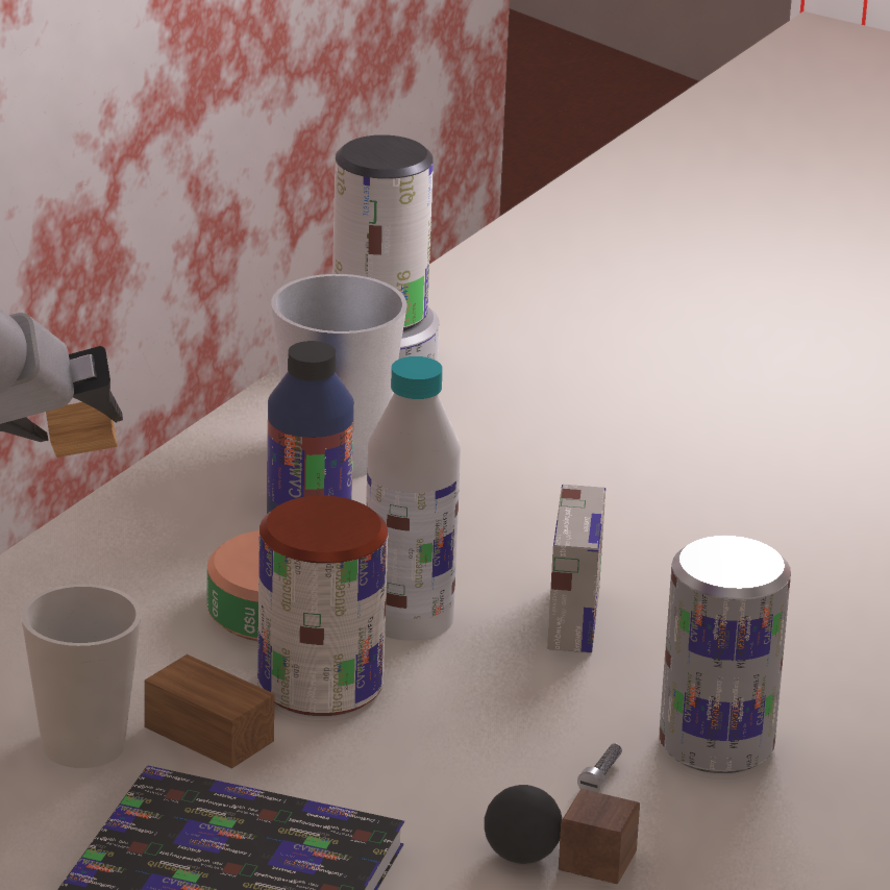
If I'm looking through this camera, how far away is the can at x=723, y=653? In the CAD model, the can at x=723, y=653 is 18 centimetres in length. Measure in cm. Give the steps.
Real size = 18.0 cm (your figure)
Edges: (714, 772), (733, 537)
Size in the image = √((733 − 714)² + (772 − 537)²) = 236 px
Focal length ≈ 3560 px
Distance from the camera = focal length × real size / size in the image = 3560 × 18.0 / 236 = 271.5 cm
